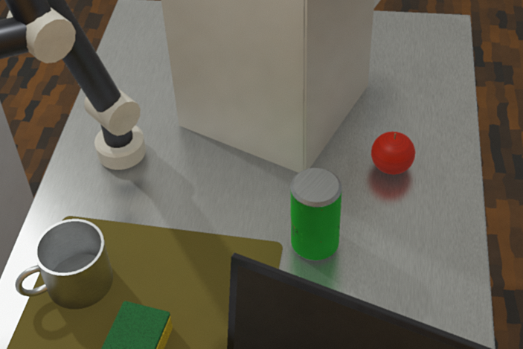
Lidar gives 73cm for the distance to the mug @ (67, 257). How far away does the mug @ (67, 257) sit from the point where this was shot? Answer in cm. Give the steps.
Depth ≈ 73.0 cm (as stated)
No estimate is needed, so the answer is 73.0 cm.
